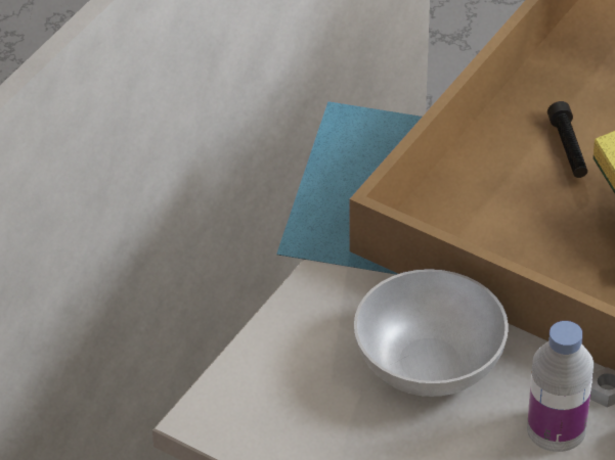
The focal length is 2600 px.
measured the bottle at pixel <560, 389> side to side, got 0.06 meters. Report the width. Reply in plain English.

For the bottle at pixel <560, 389>, the width is 0.06 meters.

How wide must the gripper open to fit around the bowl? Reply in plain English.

In reality, the bowl is 0.16 meters wide.

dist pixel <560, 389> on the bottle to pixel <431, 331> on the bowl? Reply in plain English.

The direct distance between pixel <560, 389> on the bottle and pixel <431, 331> on the bowl works out to 0.22 meters.

